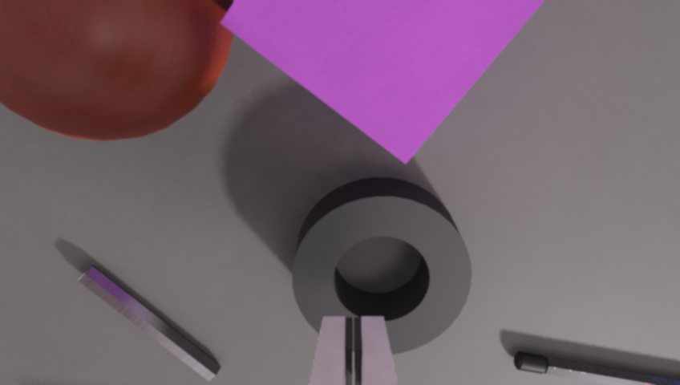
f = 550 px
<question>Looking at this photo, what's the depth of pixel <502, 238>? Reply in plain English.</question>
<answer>It's about 20 cm away.</answer>
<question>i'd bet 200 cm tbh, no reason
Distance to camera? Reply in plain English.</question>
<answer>Looks like 20 cm.</answer>
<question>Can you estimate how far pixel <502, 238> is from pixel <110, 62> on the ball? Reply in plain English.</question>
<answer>Around 14 cm.</answer>
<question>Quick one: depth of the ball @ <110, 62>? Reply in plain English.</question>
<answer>Roughly 11 cm from the viewpoint.</answer>
